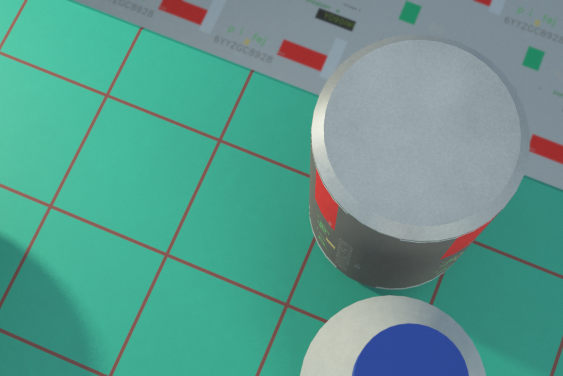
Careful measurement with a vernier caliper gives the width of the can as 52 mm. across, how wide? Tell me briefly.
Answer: 52 mm
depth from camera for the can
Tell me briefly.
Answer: The depth is 204 mm.
